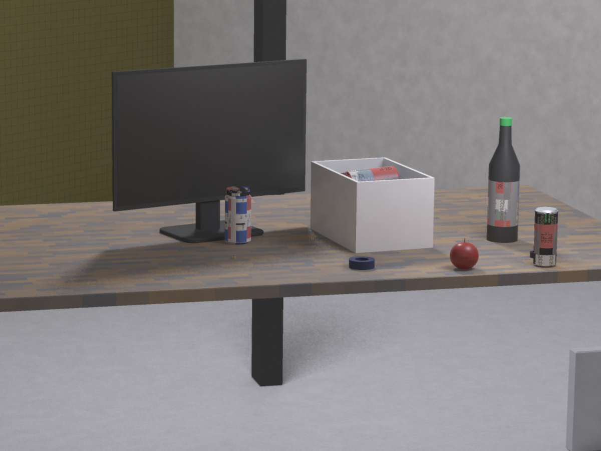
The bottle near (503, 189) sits 5 m from the camera.
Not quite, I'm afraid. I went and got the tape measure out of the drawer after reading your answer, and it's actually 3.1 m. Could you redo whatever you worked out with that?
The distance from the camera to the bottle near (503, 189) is 3.1 m.
